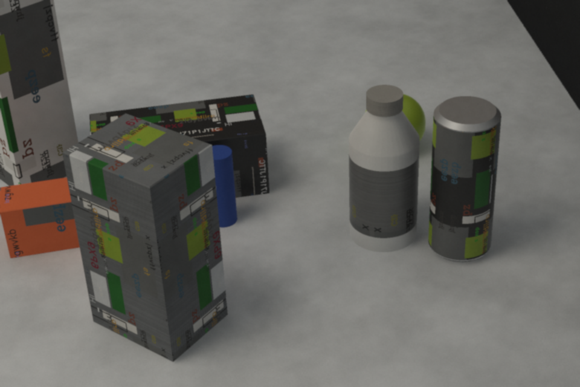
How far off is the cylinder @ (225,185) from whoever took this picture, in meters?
0.942
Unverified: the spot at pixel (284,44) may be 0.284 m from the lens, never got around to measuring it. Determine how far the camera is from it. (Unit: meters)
1.264
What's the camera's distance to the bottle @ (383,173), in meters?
0.883
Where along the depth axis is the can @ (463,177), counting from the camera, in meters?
0.86
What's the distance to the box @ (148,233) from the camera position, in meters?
0.761
